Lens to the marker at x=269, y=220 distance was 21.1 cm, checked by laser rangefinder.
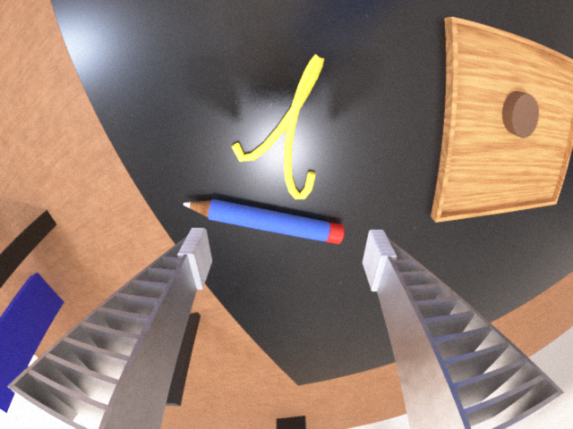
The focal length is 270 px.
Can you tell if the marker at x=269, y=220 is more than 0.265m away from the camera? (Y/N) N.
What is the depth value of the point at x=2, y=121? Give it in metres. 0.67m.
